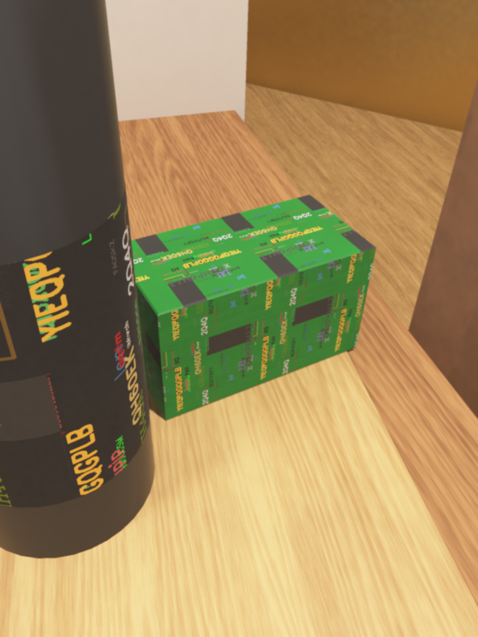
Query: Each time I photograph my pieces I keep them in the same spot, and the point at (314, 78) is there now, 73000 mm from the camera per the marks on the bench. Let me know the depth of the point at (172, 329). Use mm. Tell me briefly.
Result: Looks like 287 mm.
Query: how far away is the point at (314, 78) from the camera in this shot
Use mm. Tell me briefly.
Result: That 73000 mm doesn't fit this picture. I'd estimate 2605 mm.
